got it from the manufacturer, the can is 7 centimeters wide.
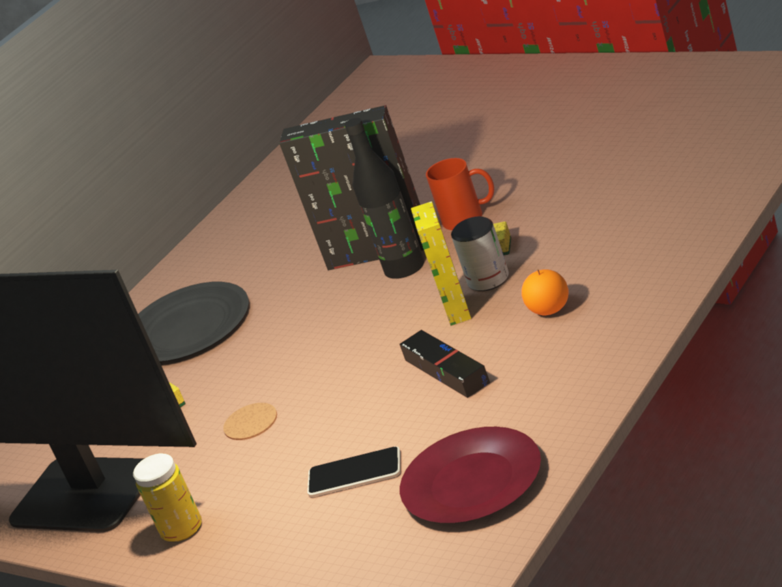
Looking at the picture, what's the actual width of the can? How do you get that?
True size ≈ 7.0 cm (as stated)
No estimate is needed, so the answer is 7.0 cm.
